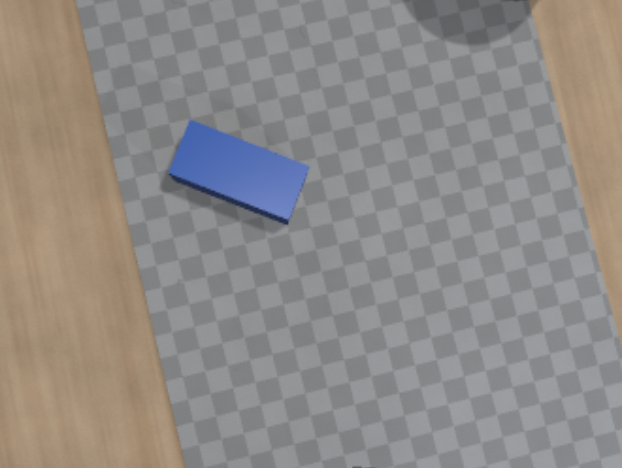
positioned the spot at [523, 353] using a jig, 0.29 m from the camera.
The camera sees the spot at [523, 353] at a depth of 0.29 m.
